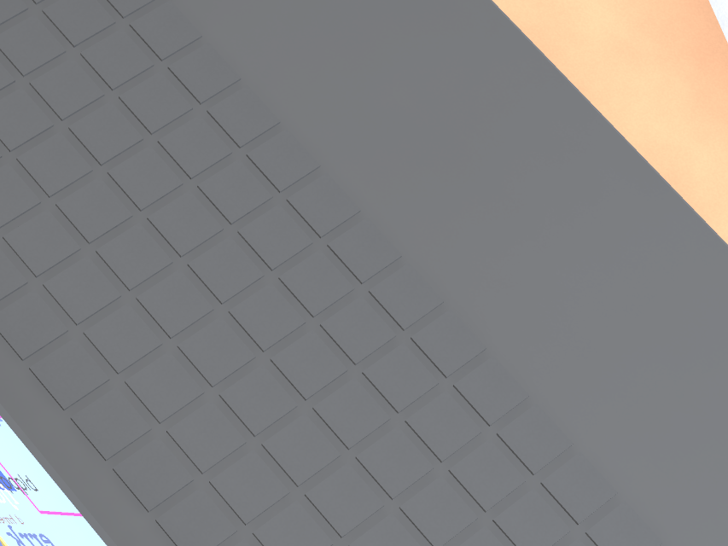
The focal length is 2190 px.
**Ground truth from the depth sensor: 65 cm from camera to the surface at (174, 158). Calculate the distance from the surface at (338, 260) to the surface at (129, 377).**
7 cm

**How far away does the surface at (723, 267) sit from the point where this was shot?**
67 cm

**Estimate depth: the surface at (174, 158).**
65 cm

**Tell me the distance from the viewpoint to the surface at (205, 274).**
63 cm

